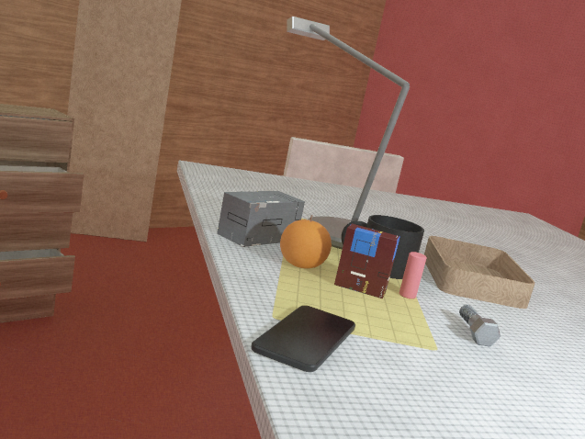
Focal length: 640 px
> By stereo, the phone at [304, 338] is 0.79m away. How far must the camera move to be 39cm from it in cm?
That would be 40cm.
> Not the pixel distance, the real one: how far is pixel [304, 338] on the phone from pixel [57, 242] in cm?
It comes to 186.3cm.
